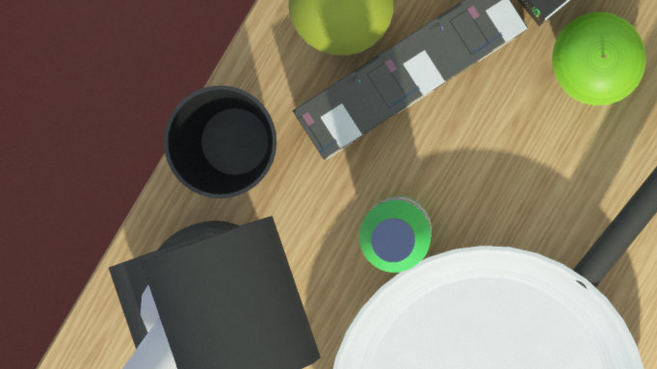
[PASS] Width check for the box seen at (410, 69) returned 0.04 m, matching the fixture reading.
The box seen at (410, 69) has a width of 0.04 m.
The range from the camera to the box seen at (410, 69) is 1.08 m.
